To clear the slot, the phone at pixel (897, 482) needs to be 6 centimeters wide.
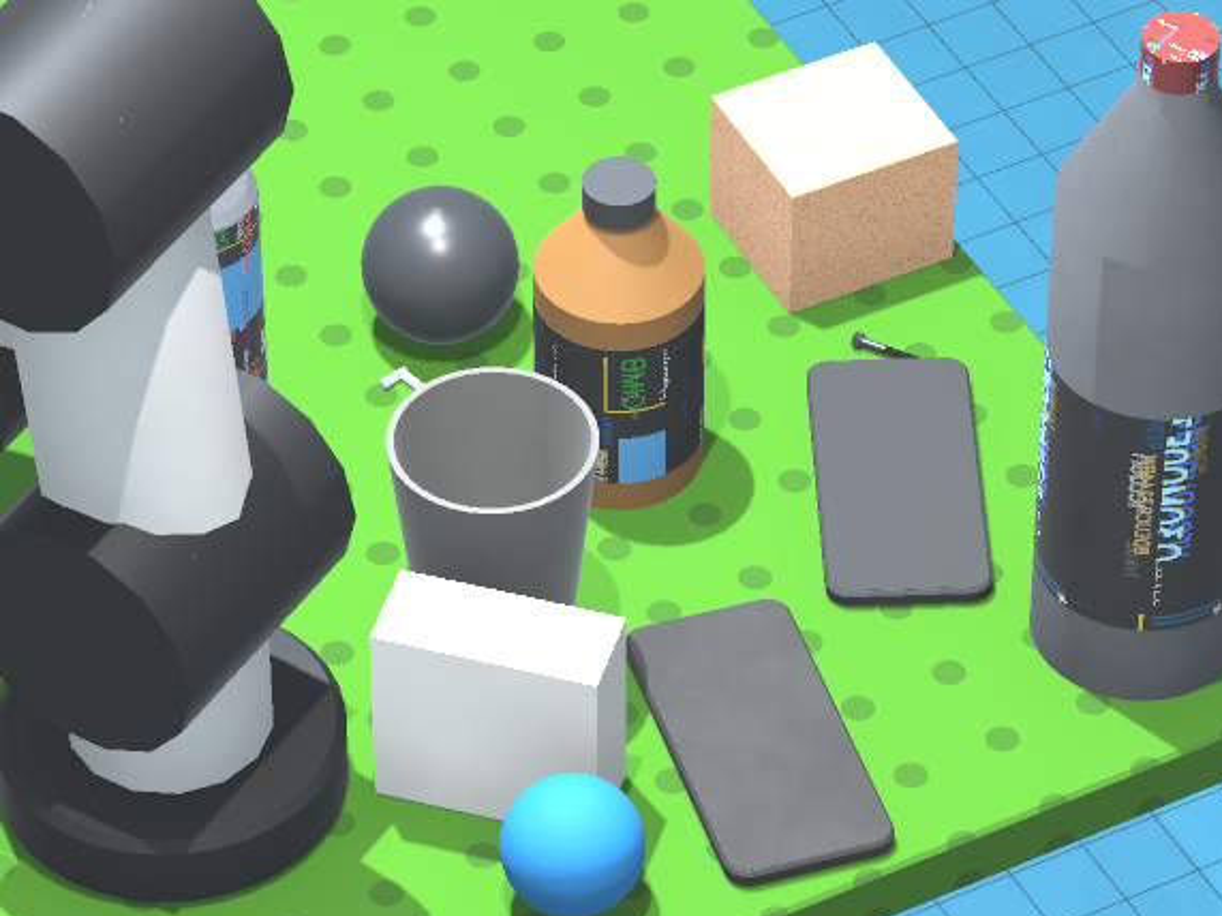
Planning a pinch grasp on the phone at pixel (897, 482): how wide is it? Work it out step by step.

Depth ≈ 284.5 cm
Opposite edges: (815, 488), (980, 473)
Apparent size = √((980 − 815)² + (488 − 473)²) = 166 px
Focal length ≈ 6880 px
Physical size = depth × apparent size / focal length = 284.5 × 166 / 6880 = 6.9 cm
